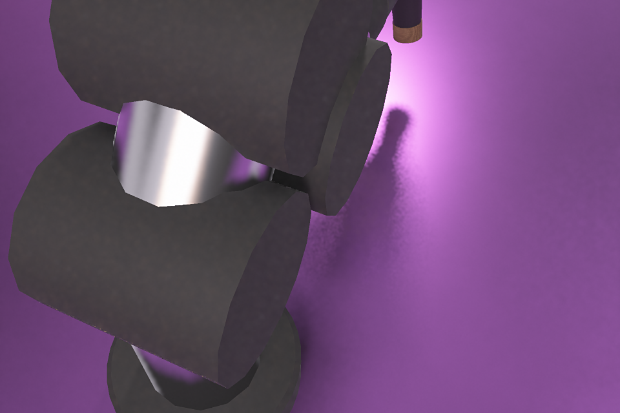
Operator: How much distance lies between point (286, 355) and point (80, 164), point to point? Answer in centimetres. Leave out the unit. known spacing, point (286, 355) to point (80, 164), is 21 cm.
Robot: 21
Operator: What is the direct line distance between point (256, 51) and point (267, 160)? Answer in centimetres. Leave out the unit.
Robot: 5.2
